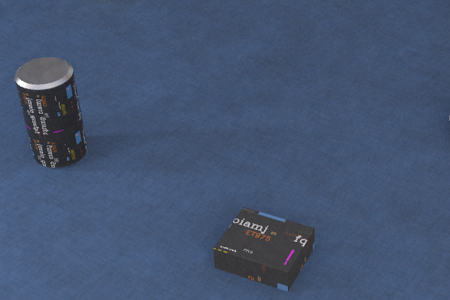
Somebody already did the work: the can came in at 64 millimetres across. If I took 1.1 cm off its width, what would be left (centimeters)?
5.3 cm
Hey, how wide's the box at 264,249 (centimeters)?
9.1 cm
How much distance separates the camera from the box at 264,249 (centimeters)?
90.8 cm
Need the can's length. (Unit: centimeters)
13.2 cm
